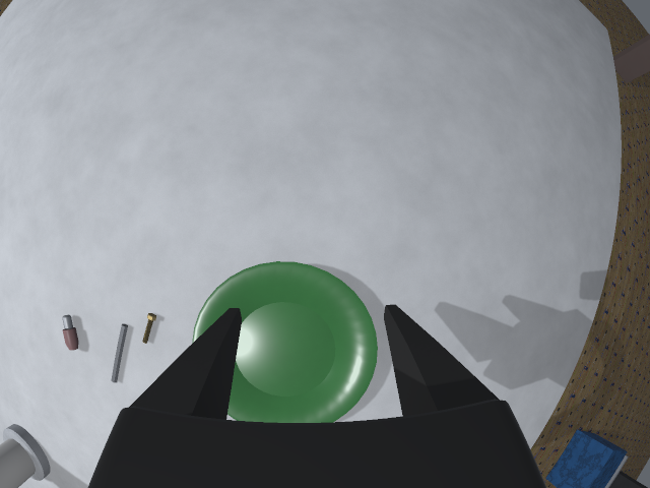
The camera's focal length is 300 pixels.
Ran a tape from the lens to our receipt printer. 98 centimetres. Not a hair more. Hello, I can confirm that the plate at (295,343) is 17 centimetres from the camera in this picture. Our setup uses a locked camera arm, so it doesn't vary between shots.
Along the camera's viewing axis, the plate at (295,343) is 17 centimetres out.
